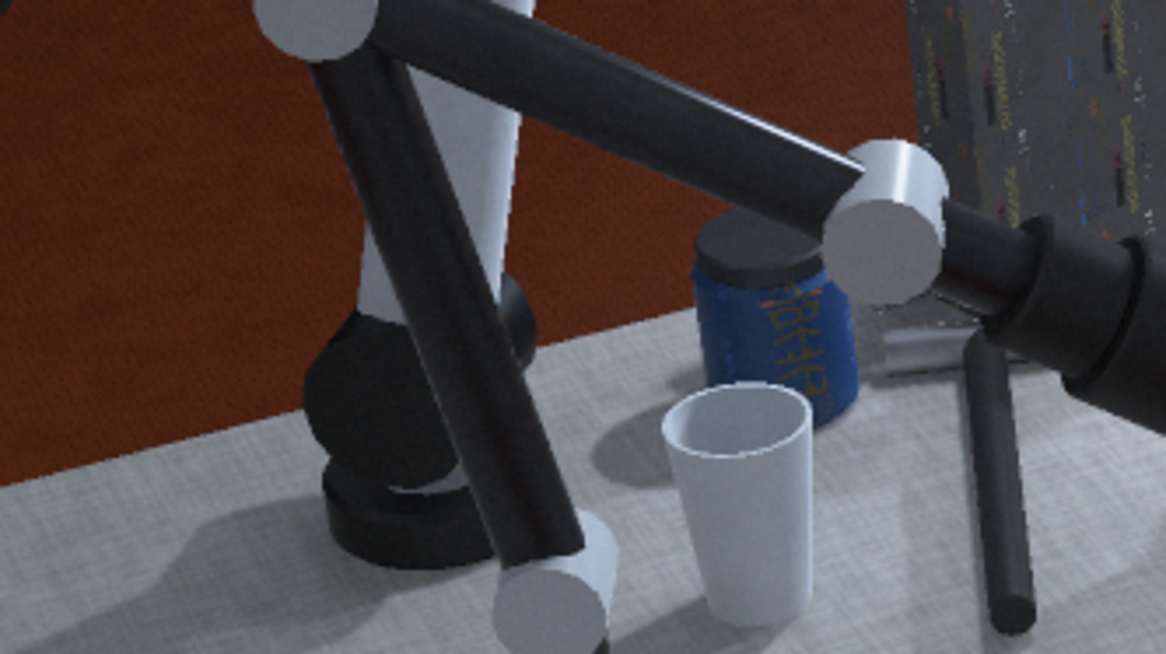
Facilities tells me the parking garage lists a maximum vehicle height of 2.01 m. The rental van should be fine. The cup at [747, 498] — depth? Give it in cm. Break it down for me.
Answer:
True size ≈ 6.7 cm
Edge pixels: (681, 503), (810, 503)
Size in pixels = 810 - 681 = 129 px
Focal length ≈ 6070 px
Depth = focal length · true size / size in pixels = 6070 · 6.7 / 129 = 315.3 cm
